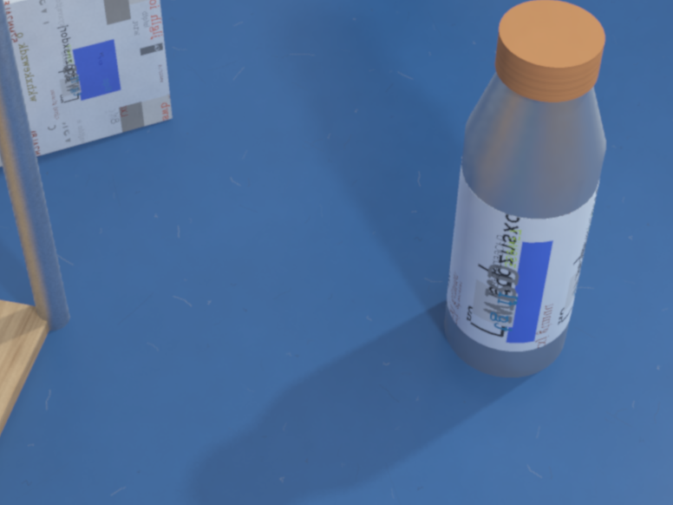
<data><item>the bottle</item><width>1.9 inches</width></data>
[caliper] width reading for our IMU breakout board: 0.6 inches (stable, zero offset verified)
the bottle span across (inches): 1.9
